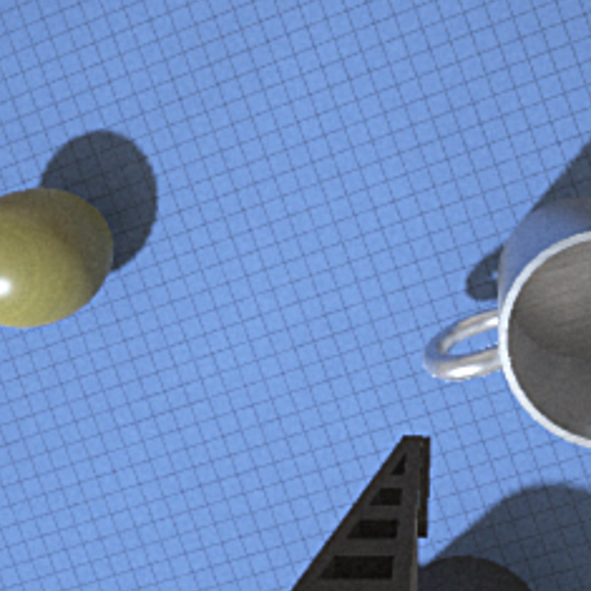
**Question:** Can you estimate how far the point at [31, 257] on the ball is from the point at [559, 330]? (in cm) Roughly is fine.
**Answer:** 25

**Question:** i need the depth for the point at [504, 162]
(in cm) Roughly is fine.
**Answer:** 28

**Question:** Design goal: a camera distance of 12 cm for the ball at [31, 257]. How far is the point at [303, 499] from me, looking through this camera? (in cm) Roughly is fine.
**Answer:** 37

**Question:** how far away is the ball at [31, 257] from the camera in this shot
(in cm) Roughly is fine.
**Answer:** 31

